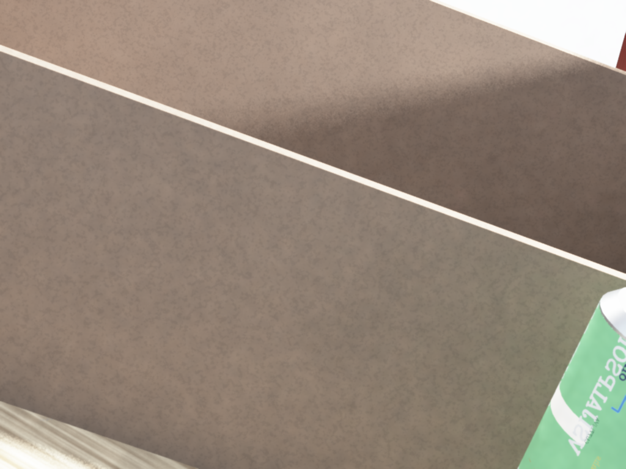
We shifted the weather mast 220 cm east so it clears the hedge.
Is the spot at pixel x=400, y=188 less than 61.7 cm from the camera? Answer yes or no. no
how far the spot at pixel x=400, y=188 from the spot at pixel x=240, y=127 7.8 cm
